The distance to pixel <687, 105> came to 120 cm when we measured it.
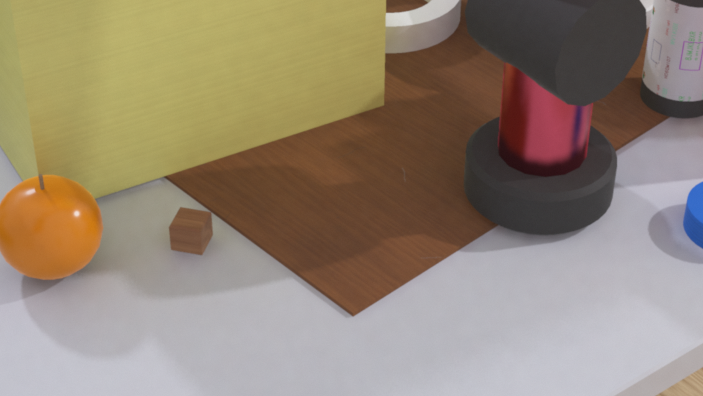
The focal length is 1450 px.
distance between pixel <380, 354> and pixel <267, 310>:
9 cm
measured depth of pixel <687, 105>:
120 cm
